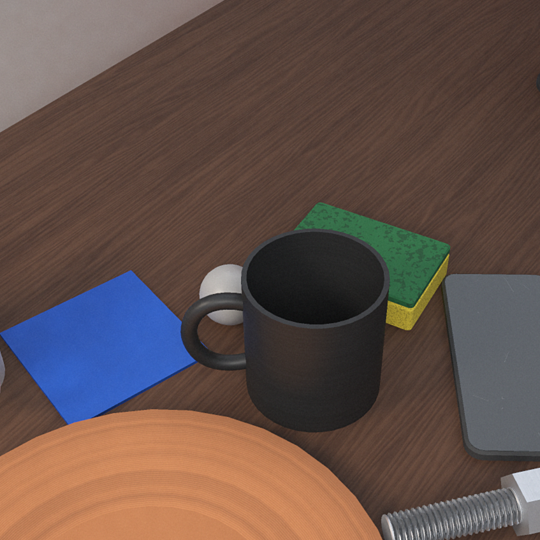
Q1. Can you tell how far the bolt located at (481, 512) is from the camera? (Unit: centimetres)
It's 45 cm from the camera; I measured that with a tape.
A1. 45

